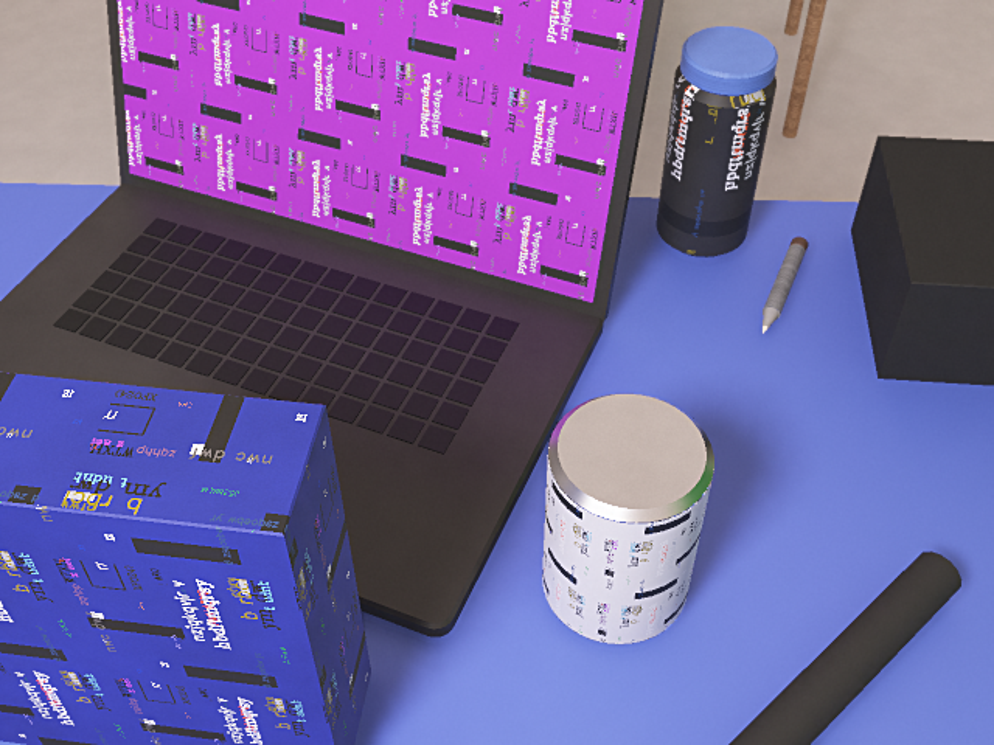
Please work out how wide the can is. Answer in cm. 7 centimetres
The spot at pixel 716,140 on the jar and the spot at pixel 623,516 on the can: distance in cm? 29.4 centimetres
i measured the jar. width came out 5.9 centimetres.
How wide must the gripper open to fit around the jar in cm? 5.9 centimetres
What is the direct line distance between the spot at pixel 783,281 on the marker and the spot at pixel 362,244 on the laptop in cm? 27.3 centimetres
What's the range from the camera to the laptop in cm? 75.4 centimetres
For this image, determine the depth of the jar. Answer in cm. 69.3 centimetres
